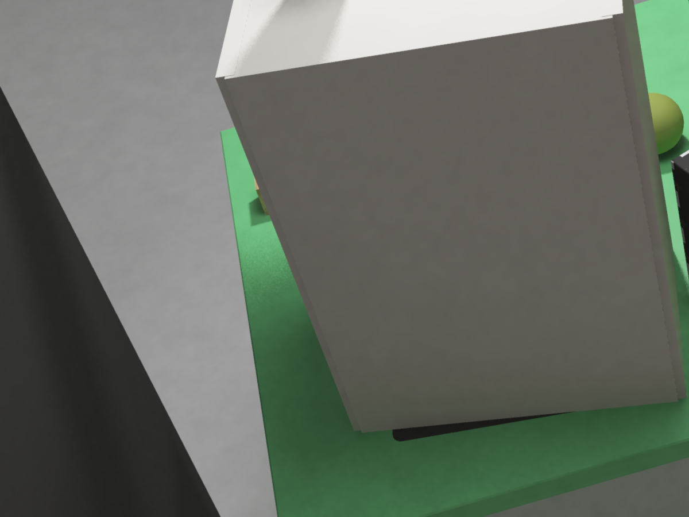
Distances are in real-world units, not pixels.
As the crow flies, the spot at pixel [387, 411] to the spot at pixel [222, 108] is 2.15 m.
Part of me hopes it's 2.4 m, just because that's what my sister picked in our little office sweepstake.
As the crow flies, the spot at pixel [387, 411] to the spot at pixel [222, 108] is 2.15 m.
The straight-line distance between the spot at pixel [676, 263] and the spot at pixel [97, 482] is 0.77 m.
